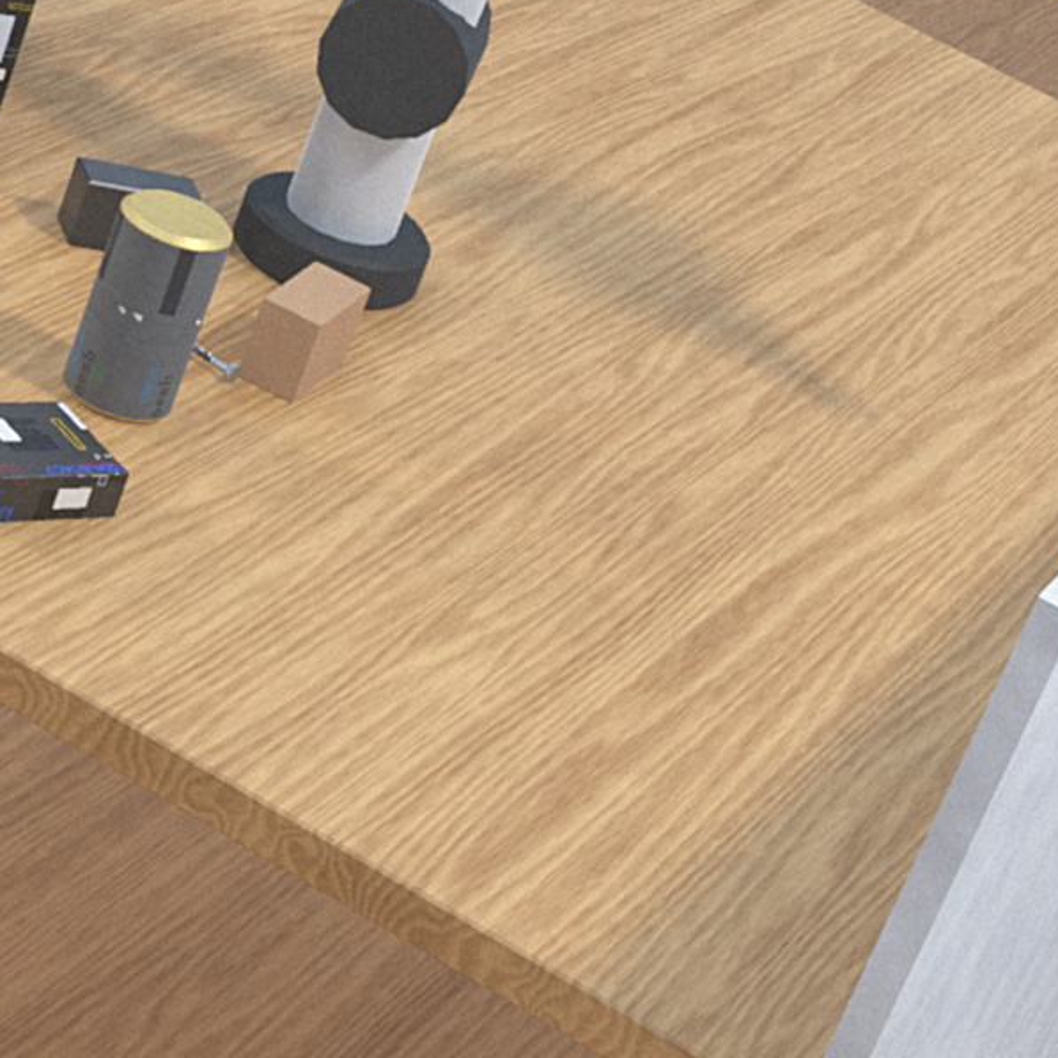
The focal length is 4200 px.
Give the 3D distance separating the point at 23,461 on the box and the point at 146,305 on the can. 15 centimetres
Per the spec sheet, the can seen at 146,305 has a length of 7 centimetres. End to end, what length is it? 7 centimetres
